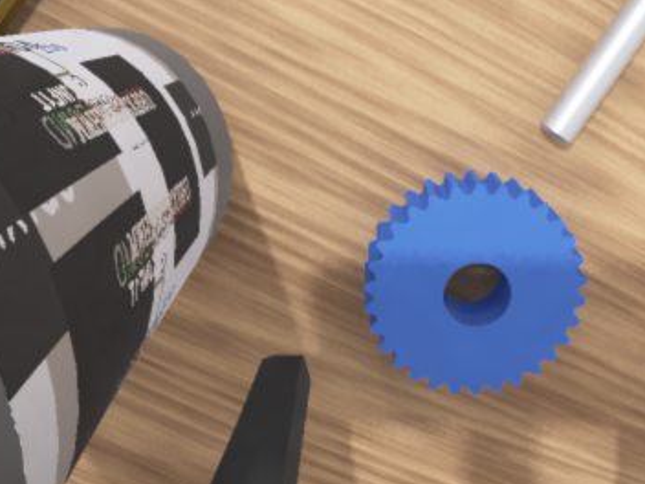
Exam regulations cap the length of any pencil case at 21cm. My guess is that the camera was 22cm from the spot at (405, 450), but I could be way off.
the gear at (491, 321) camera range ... 14cm
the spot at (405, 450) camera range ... 16cm
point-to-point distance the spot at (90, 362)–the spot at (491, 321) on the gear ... 9cm
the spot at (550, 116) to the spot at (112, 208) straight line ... 9cm
